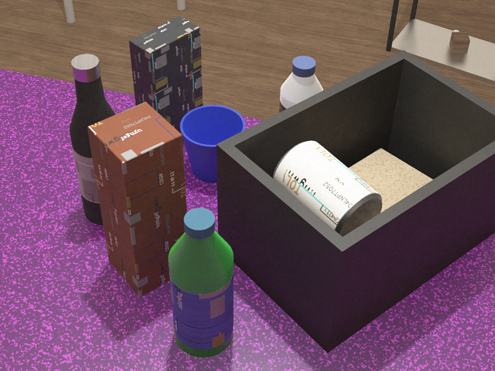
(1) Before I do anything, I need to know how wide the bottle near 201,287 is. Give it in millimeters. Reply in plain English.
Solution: The physical width of the bottle near 201,287 comes out to 64 mm.
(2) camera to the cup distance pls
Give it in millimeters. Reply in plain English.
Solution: The camera is separated from the cup by 1099 mm.
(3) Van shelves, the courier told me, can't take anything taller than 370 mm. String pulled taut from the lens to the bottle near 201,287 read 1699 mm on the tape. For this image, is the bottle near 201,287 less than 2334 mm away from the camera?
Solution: yes
